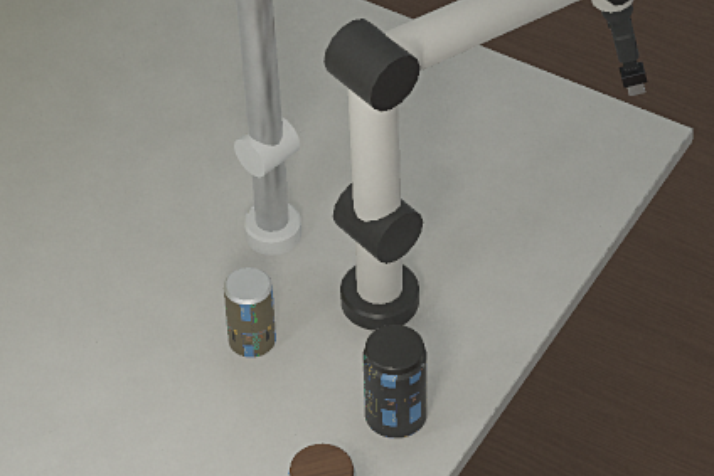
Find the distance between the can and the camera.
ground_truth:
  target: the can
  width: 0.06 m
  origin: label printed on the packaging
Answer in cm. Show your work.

Real span = 6.0 cm (your figure)
Edge pixels: (225, 314), (272, 310)
Span in pixels = √((272 - 225)² + (314 - 310)²) = 47 px
Focal length ≈ 2680 px
Distance = focal length × real span / span in pixels = 2680 × 6.0 / 47 = 342.1 cm
